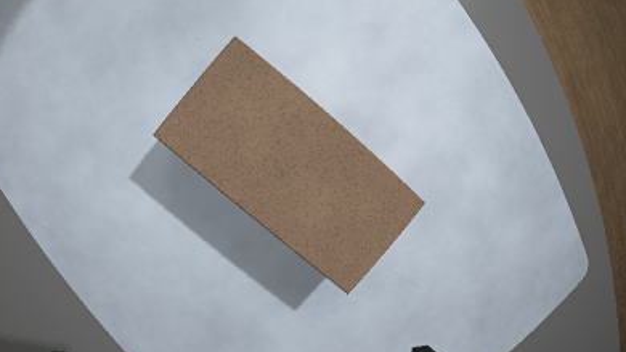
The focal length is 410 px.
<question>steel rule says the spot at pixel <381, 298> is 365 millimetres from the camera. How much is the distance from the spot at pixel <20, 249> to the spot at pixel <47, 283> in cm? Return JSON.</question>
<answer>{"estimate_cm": 4.2}</answer>
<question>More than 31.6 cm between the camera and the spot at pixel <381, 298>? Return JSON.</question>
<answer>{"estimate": true}</answer>
